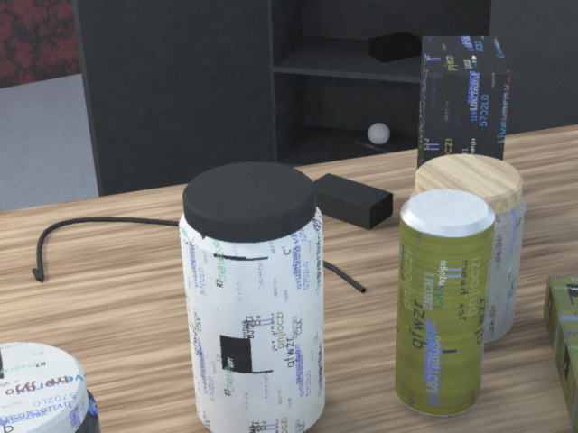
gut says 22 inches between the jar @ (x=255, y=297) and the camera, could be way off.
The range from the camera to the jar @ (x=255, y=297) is 19 inches.
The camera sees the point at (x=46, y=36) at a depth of 122 inches.
